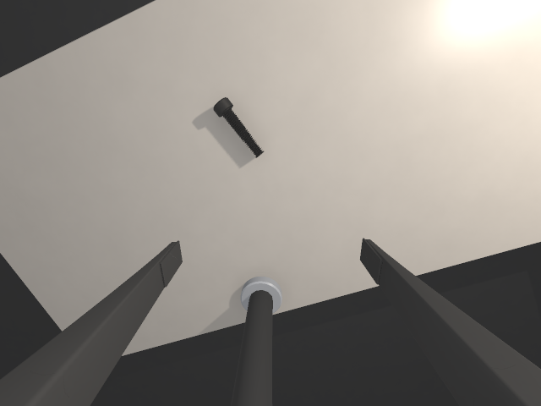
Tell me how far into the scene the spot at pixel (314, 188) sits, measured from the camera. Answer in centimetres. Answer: 43.1
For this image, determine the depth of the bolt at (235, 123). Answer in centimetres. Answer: 37.8
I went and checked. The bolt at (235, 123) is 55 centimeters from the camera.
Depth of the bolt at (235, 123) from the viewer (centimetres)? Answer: 55
